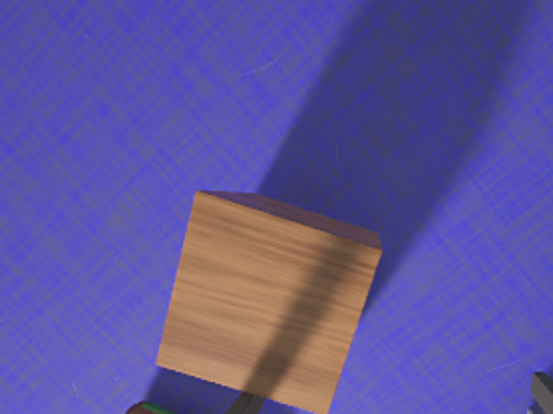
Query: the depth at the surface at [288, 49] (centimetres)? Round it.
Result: I'd estimate 19 centimeters.
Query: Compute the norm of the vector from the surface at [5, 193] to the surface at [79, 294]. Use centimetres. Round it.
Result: Estimated: 6 centimeters.
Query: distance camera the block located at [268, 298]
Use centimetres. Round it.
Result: 13 centimeters.
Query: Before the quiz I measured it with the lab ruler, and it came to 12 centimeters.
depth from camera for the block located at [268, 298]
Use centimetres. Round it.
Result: It's 12 centimeters.
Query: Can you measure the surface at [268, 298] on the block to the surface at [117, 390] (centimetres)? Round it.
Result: I get 13 centimeters.
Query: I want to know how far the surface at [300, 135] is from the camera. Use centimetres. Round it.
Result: That's 18 centimeters.
